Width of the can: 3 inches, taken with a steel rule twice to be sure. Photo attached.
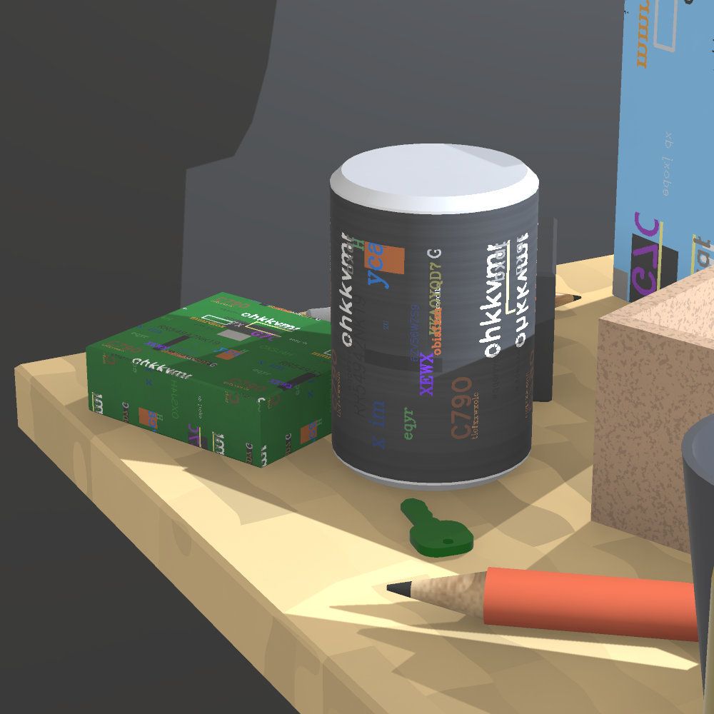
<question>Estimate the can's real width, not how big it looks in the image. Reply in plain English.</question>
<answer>3 inches wide.</answer>
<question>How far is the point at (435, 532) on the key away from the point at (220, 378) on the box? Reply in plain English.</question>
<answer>5 inches</answer>
